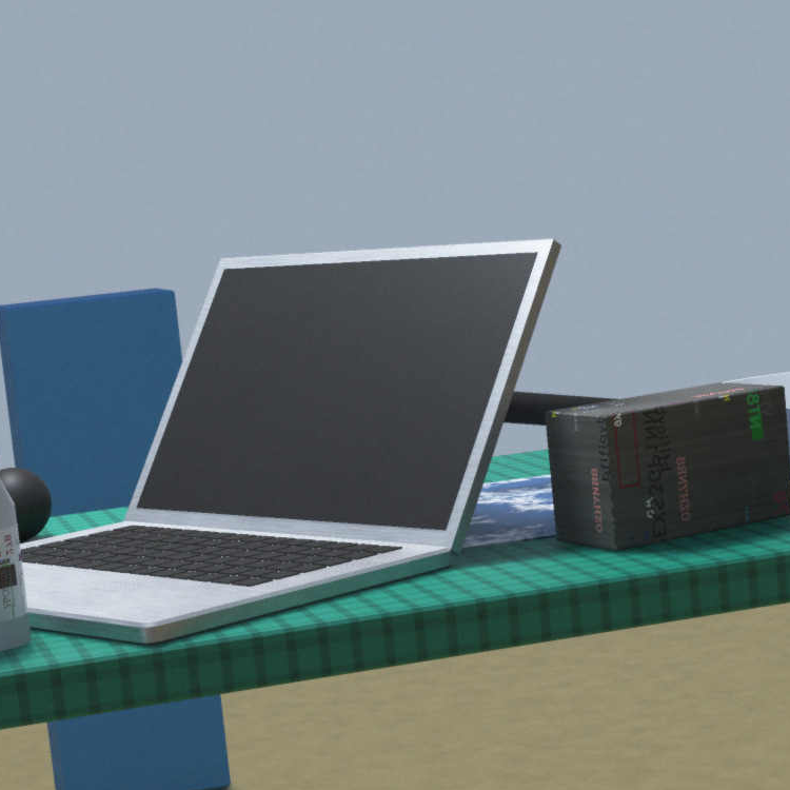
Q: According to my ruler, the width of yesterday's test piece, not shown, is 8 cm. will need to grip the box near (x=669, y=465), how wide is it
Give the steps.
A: Depth ≈ 132.0 cm
Edge pixels: (658, 393), (682, 537)
Span in pixels = √((682 − 658)² + (537 − 393)²) = 146 px
Focal length ≈ 2300 px
Real span = depth × span in pixels / focal length = 132.0 × 146 / 2300 = 8.4 cm
